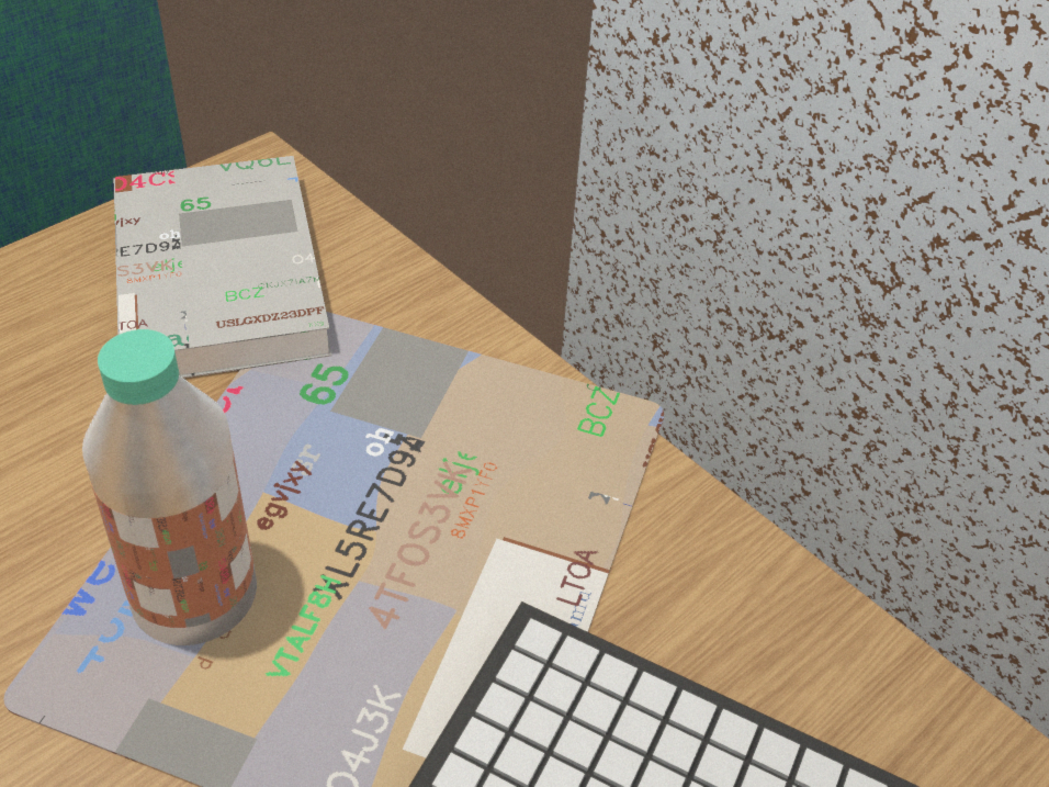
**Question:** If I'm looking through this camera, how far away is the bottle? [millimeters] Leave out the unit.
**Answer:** 501

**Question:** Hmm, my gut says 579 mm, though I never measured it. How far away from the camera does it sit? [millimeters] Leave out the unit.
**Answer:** 501

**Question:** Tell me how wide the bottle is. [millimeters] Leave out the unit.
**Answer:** 58

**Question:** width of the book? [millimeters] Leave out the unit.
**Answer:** 118

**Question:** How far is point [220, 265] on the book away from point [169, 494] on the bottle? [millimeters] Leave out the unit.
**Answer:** 263

